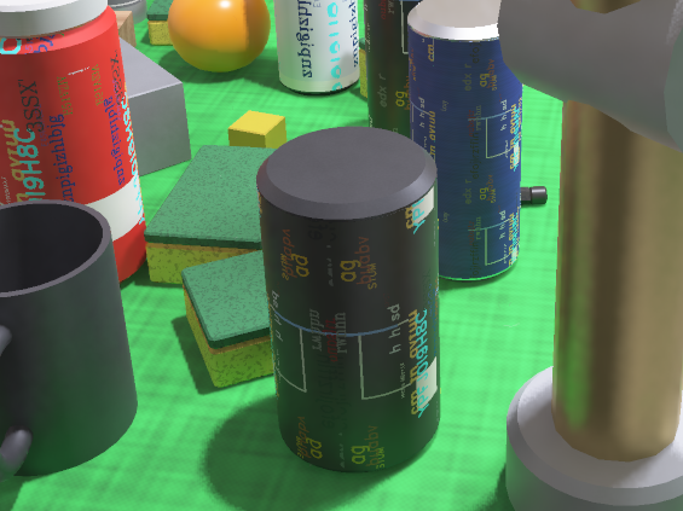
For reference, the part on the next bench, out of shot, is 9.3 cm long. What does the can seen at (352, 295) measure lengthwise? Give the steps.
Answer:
Distance ~ 45.1 cm
Endpoints: (345, 127), (352, 471)
Size in the image = sqrt((352 - 345)**2 + (471 - 127)**2) = 344 px
Focal length ~ 1180 px
Physical size = distance * size in the image / focal length = 45.1 * 344 / 1180 = 13.1 cm
